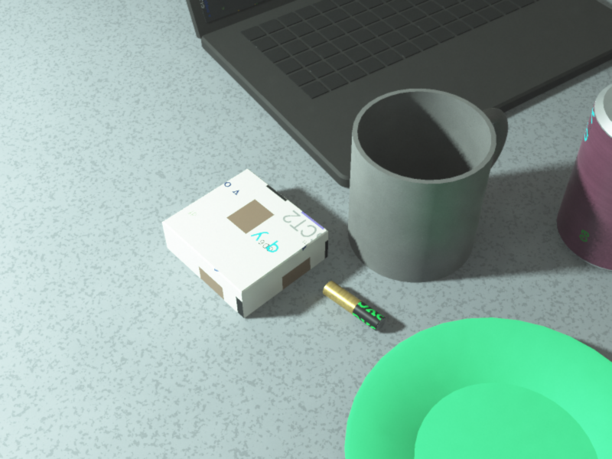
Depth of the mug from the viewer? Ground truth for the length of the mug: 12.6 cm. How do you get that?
True size ≈ 12.6 cm, as given
Opposite edges: (385, 276), (442, 91)
Size in pixels = √((442 − 385)² + (276 − 91)²) = 194 px
Focal length ≈ 800 px
Depth = focal length × true size / size in pixels = 800 × 12.6 / 194 = 52.0 cm
